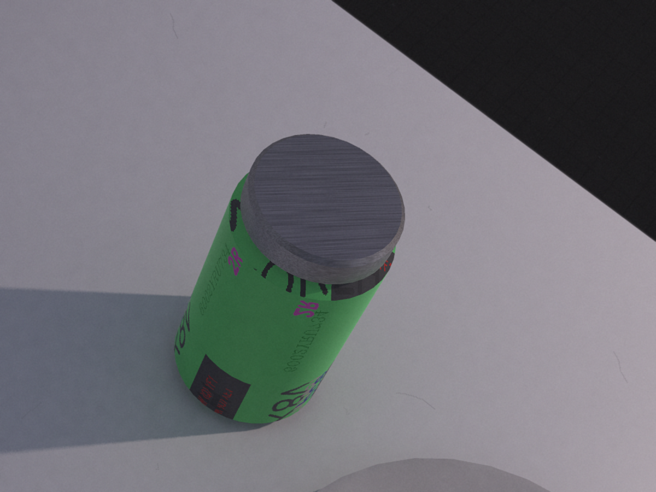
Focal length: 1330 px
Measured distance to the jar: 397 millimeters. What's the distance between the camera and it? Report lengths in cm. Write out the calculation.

Depth = 39.7 cm, as given
So the depth is 39.7 cm.
